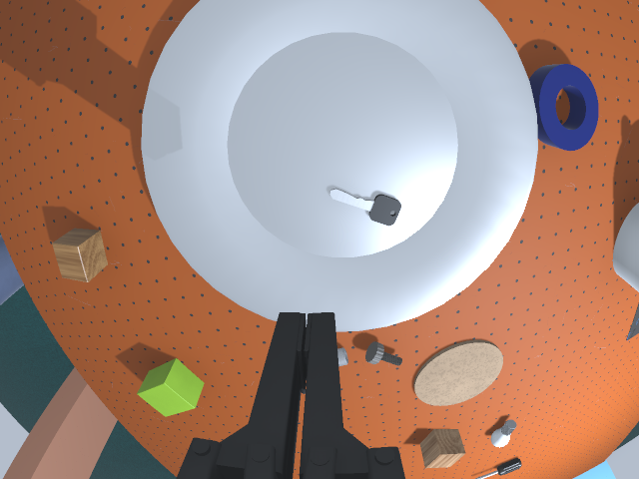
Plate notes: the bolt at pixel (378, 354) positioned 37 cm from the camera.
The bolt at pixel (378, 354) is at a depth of 37 cm.
